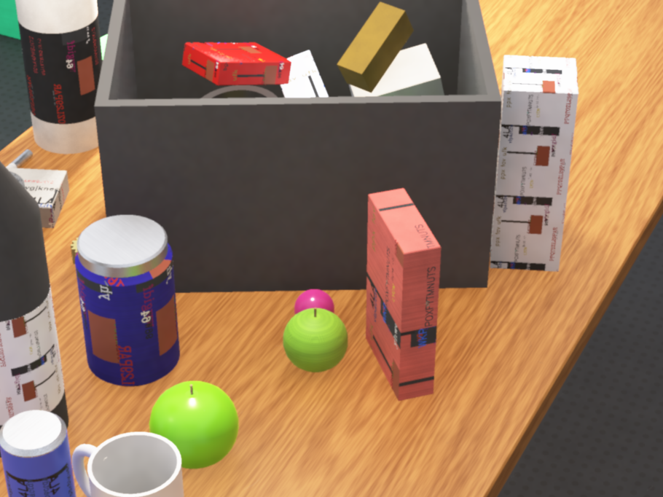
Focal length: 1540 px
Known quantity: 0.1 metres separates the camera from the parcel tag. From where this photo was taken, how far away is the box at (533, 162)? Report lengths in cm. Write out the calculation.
Physical size ≈ 7.2 cm
Endpoints: (497, 160), (569, 165)
Size in pixels = √((569 - 497)² + (165 - 160)²) = 72 px
Depth = focal length · physical size / size in pixels = 1540 · 7.2 / 72 = 154.0 cm
